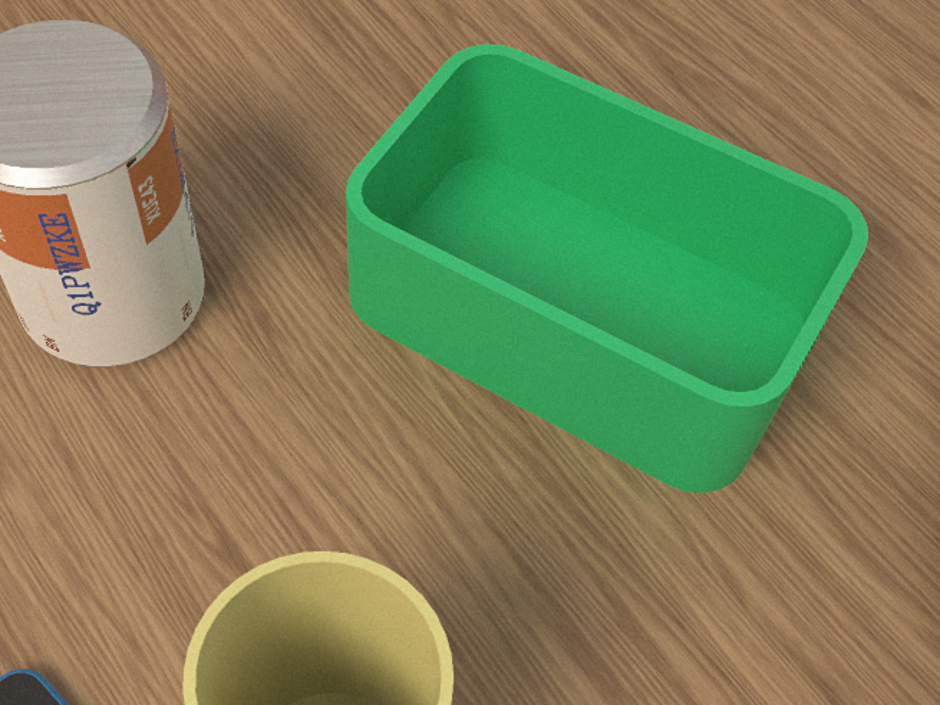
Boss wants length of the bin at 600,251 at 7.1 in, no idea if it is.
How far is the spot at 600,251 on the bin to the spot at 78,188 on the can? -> About 8.6 in.
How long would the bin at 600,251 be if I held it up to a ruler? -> About 6.7 in.
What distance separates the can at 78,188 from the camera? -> About 15.4 in.
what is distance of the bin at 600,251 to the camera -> About 19.9 in.
